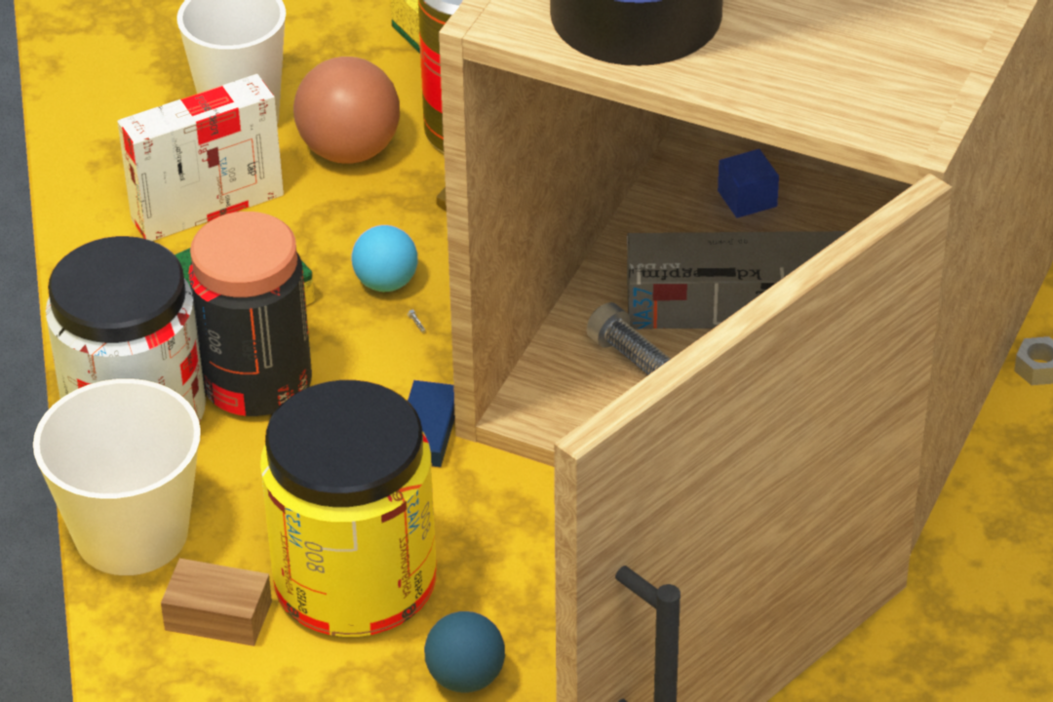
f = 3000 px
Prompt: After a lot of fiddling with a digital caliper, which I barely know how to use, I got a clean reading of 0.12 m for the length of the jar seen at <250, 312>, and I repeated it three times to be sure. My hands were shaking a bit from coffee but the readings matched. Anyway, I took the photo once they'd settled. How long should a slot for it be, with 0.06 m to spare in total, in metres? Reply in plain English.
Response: That would be 0.18 m.

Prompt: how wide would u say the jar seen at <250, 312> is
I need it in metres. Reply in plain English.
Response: 0.06 m

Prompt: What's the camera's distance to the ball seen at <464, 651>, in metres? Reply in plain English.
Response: Depth: 1.56 m.

